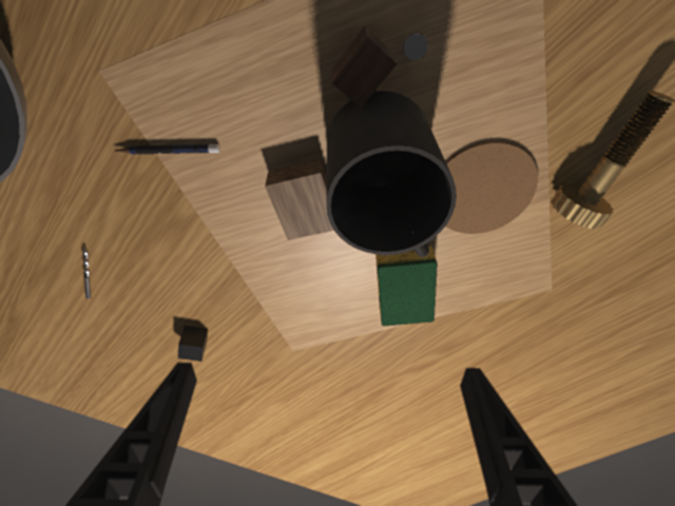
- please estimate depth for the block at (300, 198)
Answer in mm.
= 366
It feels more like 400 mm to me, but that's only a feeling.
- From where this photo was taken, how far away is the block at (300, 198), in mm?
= 366
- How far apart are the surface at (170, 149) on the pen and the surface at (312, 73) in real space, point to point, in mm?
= 136
